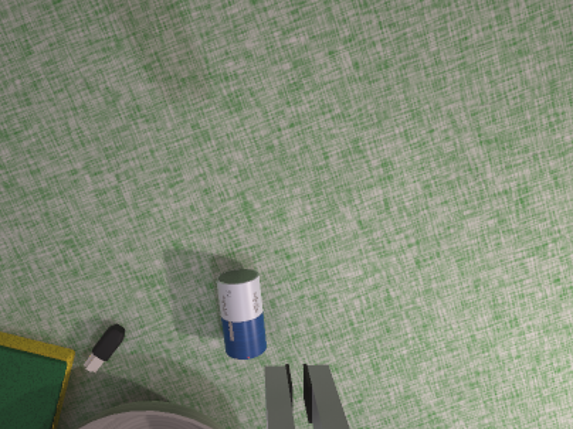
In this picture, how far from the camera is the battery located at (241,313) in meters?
0.316m

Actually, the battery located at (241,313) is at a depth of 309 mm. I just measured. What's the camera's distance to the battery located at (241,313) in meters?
0.309m

